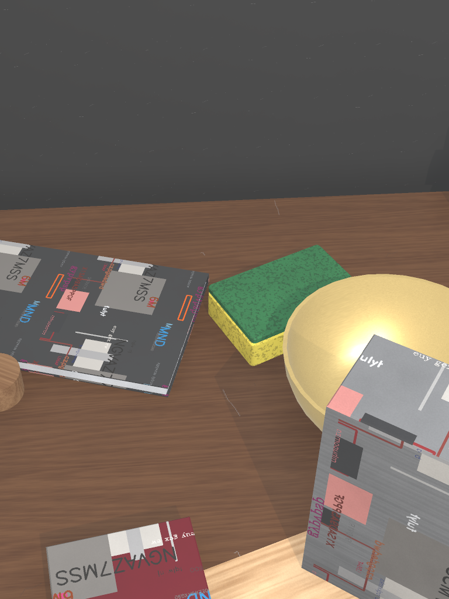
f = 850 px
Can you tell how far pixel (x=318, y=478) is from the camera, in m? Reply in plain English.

That's 0.471 m.

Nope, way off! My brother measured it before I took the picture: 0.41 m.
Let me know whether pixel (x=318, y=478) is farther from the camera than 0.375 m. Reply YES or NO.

YES.

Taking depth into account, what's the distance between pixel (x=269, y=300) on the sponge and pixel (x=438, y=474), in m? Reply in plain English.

0.245 m

